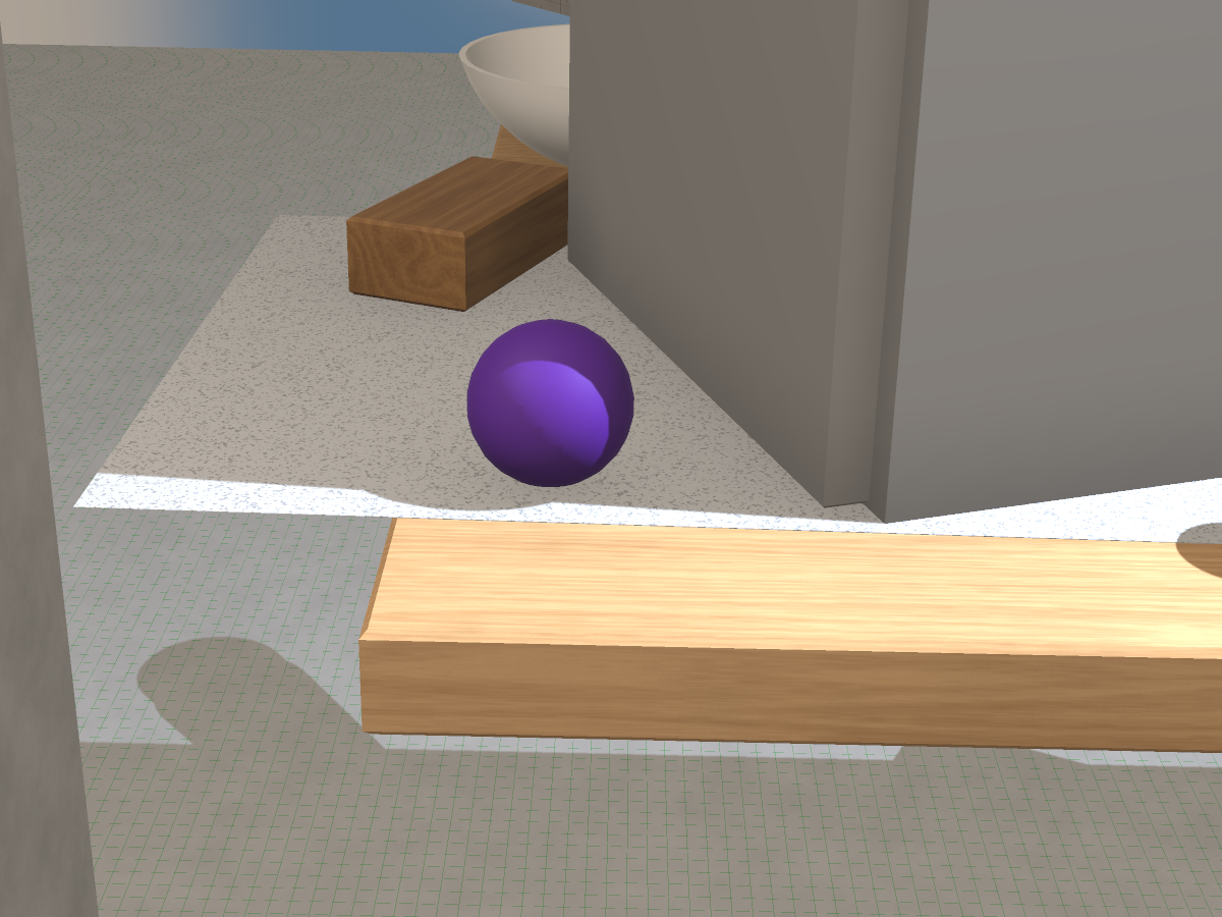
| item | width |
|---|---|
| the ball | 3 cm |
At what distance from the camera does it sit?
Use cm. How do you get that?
Physical size ≈ 3.0 cm, as given
Endpoints: (467, 402), (633, 402)
Apparent size = 633 - 467 = 166 px
Focal length ≈ 1890 px
Distance from the camera = focal length · physical size / apparent size = 1890 · 3.0 / 166 = 34.2 cm
